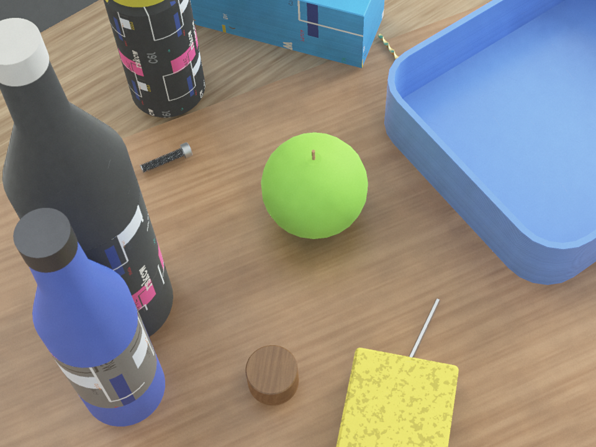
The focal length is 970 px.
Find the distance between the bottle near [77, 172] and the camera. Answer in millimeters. Close to 545 millimeters.
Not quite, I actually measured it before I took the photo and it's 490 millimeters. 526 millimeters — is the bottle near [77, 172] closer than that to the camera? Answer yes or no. yes
